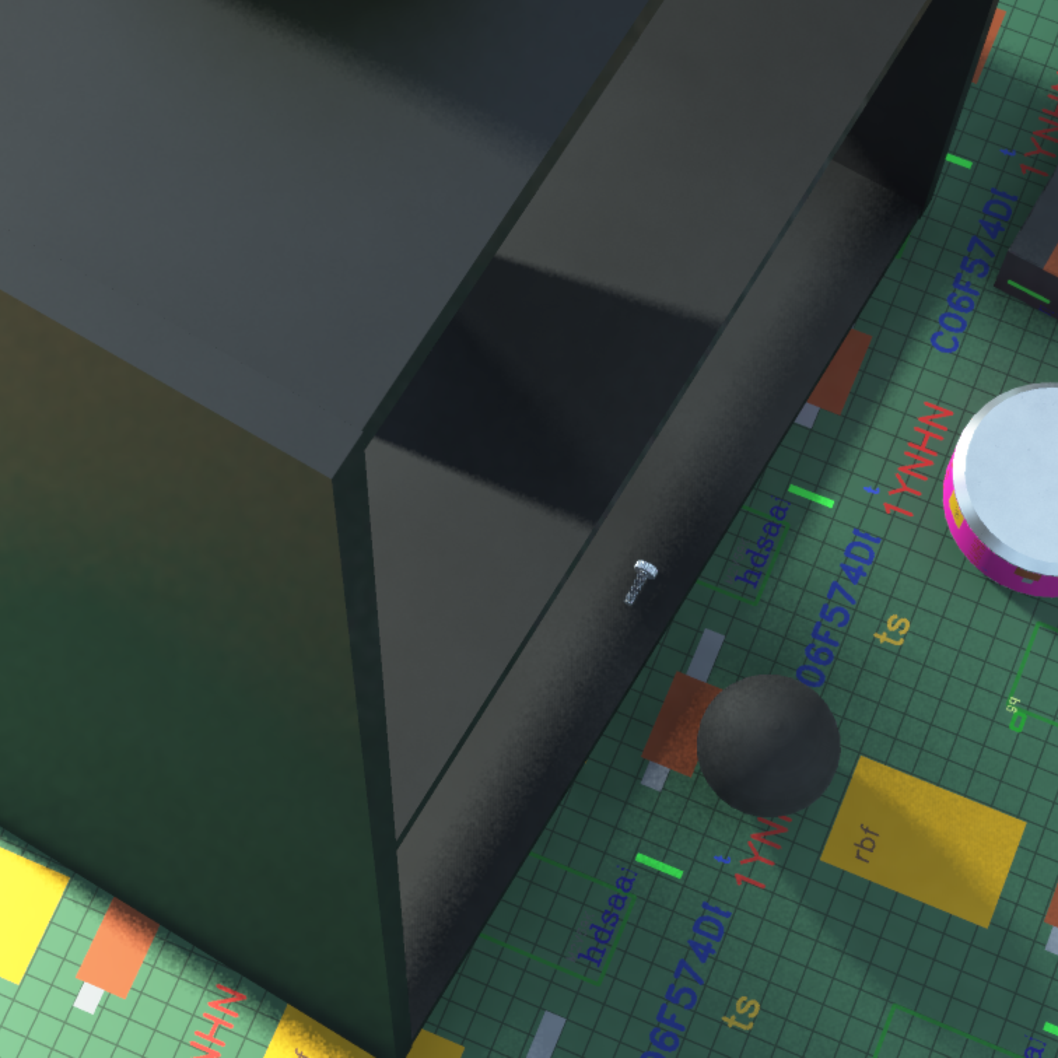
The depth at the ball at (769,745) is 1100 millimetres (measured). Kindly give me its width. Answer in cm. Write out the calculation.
Distance ≈ 110.0 cm (your figure)
Endpoints: (697, 745), (840, 745)
Span in the image = 840 − 697 = 143 px
Focal length ≈ 2930 px
Real span = distance × span in the image ÷ focal length = 110.0 × 143 ÷ 2930 = 5.4 cm
